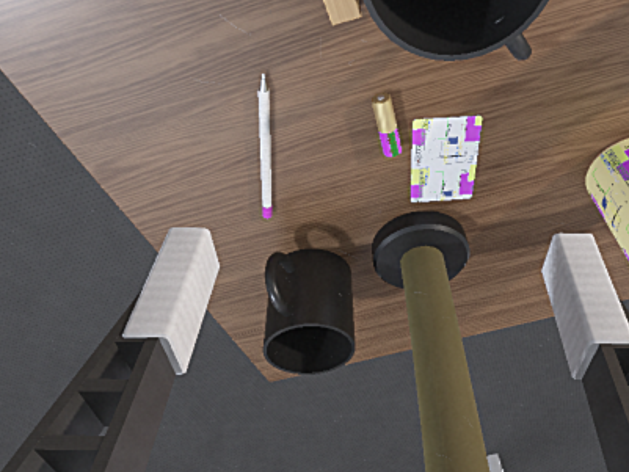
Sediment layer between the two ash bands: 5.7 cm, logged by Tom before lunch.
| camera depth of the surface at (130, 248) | 187 cm |
